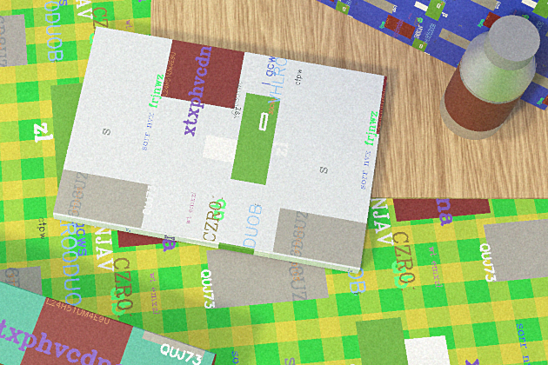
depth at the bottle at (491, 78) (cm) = 76
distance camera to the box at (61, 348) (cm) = 73
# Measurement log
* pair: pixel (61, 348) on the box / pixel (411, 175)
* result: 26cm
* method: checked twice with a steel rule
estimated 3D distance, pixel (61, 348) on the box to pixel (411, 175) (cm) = 26
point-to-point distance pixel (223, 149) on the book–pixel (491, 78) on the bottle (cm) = 18
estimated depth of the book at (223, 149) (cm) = 82
